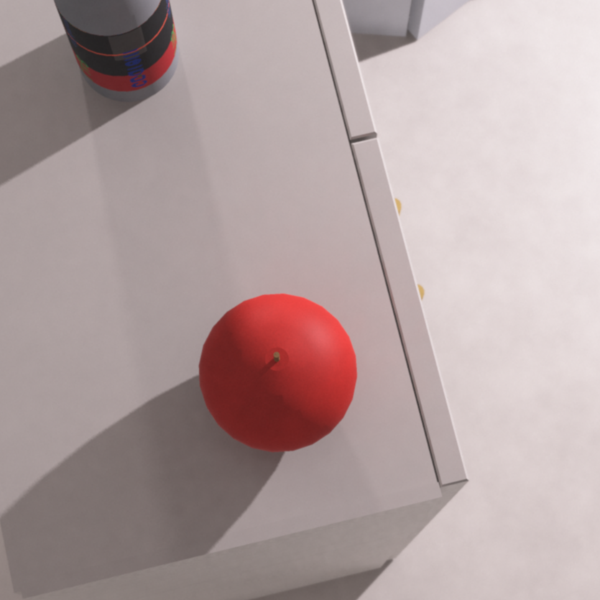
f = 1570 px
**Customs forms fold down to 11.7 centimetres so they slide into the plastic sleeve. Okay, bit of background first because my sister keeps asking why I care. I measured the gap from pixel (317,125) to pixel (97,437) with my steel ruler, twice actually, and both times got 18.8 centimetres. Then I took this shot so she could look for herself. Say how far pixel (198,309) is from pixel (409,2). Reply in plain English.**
Straight line: 67.6 centimetres.

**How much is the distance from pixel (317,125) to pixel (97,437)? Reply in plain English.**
18.8 centimetres

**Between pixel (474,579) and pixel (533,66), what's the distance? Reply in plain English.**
Straight line: 46.6 centimetres.

